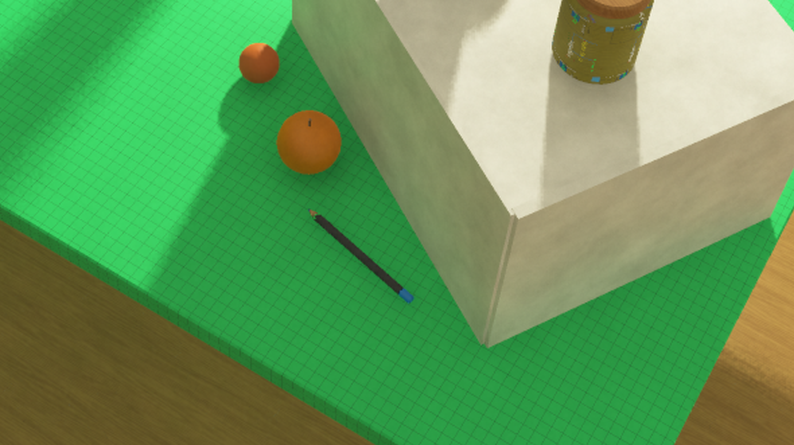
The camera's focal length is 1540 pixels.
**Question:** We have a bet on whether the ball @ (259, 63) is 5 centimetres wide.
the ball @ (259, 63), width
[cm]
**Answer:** 4 centimetres.

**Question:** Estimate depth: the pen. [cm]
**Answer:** 140 centimetres.

